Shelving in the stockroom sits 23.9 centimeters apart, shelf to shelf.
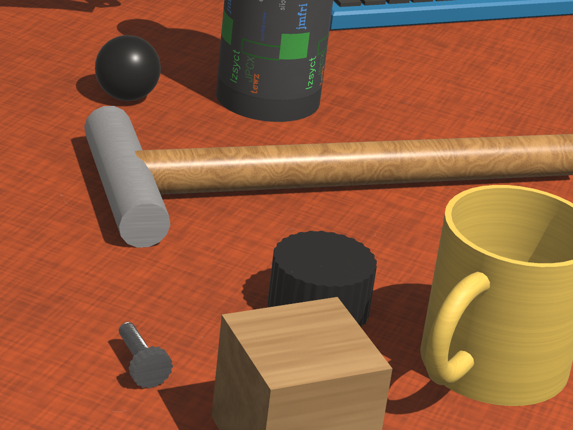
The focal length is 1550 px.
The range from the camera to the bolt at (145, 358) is 69.4 centimeters.
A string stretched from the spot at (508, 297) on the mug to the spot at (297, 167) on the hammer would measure 20.3 centimeters.
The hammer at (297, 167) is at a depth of 86 centimeters.
